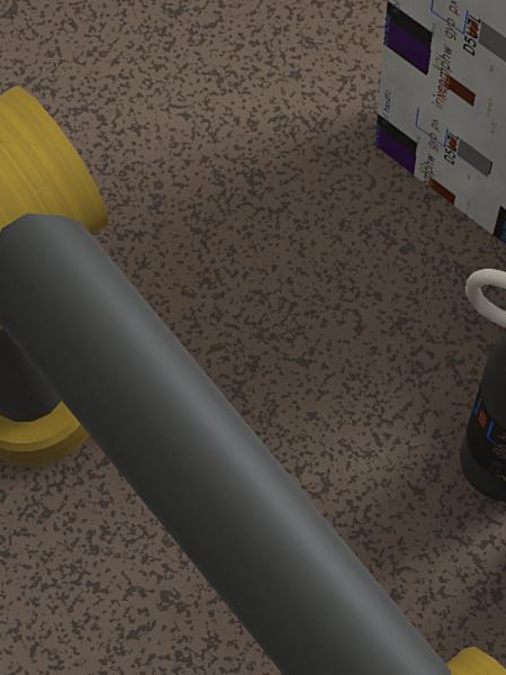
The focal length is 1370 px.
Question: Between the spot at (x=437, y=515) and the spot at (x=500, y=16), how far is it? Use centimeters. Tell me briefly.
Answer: Measured point to point, the spot at (x=500, y=16) and the spot at (x=437, y=515) are 31.1 centimetres apart.

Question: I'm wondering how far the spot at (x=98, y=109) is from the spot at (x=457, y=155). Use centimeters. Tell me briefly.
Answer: A string stretched from the spot at (x=457, y=155) to the spot at (x=98, y=109) would measure 27.1 centimetres.

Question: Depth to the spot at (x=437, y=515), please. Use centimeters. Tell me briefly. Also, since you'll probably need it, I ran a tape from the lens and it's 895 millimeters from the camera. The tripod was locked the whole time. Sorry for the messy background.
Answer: The distance between the lens and the spot at (x=437, y=515) is 89.5 centimetres.

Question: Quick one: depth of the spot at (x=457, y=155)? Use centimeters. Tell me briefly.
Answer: The range from the camera to the spot at (x=457, y=155) is 94.1 centimetres.

